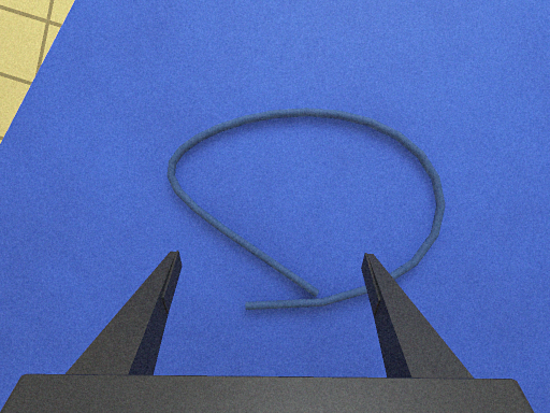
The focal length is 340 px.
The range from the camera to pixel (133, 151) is 18.9 centimetres.
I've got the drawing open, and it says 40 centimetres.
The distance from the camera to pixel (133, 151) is 40 centimetres.
